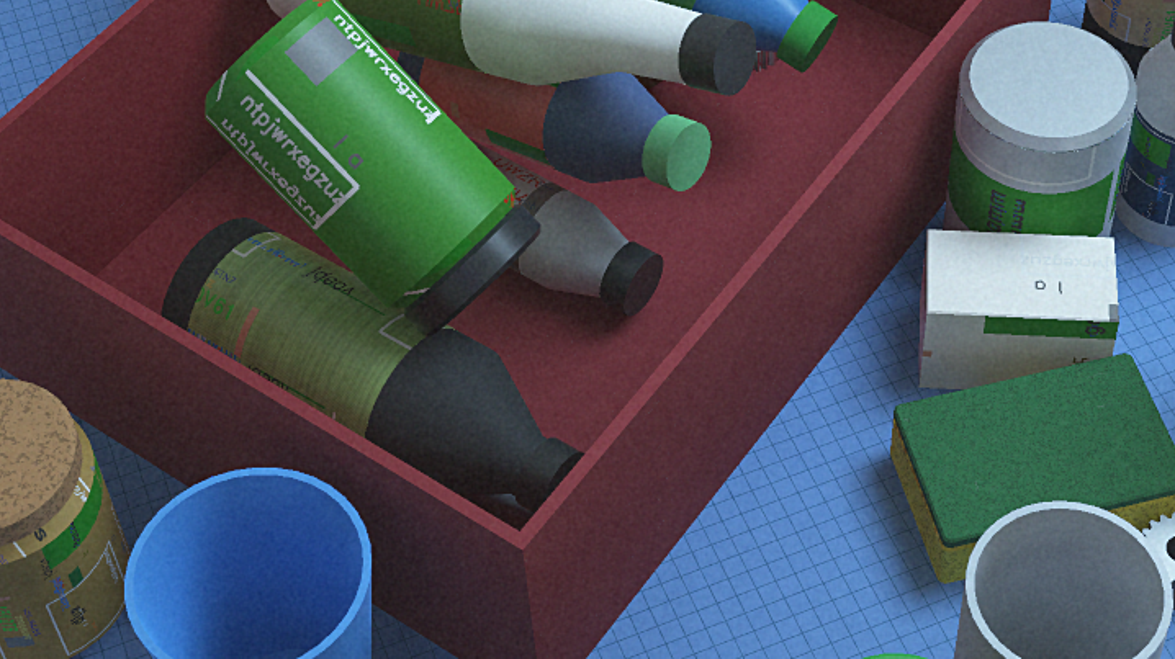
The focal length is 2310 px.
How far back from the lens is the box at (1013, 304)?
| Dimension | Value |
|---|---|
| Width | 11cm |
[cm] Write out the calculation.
Actual span = 11.0 cm (your figure)
Endpoints: (920, 309), (1118, 309)
Span in pixels = 1118 - 920 = 198 px
Distance = focal length * actual span / span in pixels = 2310 * 11.0 / 198 = 128.3 cm
